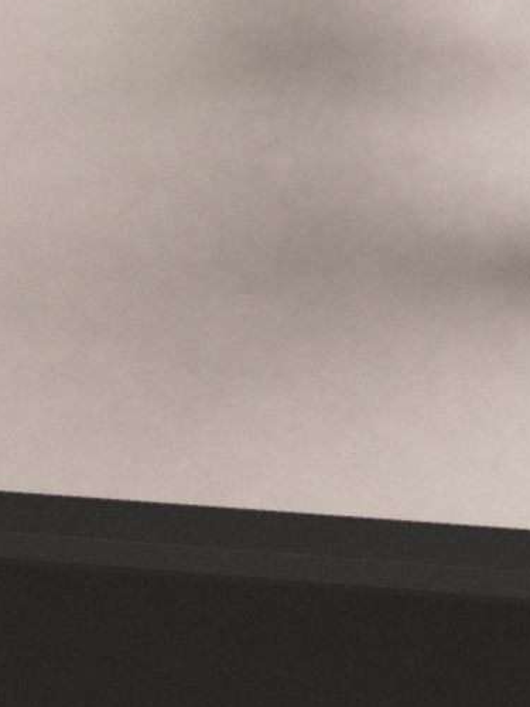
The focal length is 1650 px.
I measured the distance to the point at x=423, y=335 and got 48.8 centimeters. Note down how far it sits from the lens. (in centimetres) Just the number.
48.8
